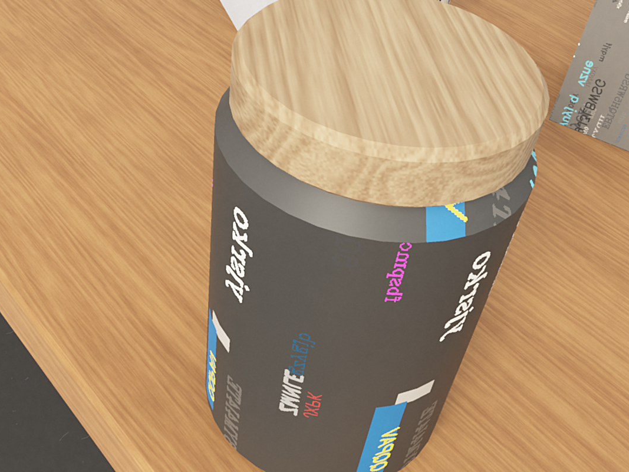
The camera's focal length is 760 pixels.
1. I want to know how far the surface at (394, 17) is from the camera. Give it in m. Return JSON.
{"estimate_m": 0.18}
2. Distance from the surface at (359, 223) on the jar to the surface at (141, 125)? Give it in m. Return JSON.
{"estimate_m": 0.219}
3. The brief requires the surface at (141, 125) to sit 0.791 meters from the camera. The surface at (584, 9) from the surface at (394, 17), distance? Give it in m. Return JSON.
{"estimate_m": 0.366}
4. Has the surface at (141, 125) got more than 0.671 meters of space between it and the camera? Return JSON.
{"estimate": false}
